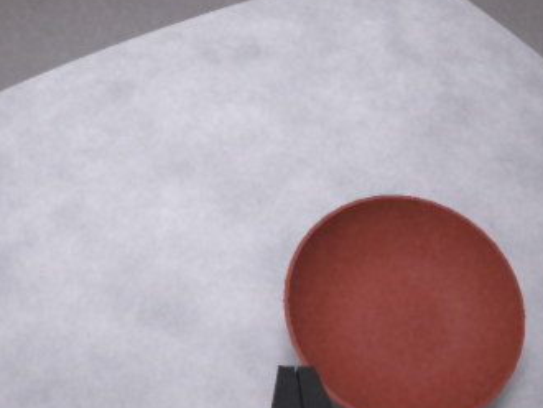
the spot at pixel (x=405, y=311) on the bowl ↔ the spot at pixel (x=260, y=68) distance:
28.1 centimetres.
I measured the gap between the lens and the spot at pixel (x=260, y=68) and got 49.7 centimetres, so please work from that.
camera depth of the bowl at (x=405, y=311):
34.9 centimetres.
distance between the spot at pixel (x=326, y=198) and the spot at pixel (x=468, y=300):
14.1 centimetres.
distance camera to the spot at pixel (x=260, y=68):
49.7 centimetres.
